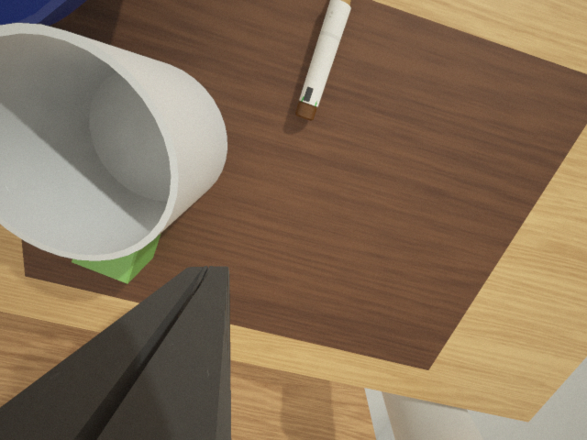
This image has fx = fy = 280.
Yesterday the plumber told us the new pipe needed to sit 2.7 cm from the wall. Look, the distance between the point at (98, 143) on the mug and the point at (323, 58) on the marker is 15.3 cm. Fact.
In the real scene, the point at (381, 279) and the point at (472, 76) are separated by 14.9 cm, point to point.
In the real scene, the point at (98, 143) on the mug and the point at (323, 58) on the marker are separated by 15.3 cm, point to point.
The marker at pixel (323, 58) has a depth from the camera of 15.7 cm.
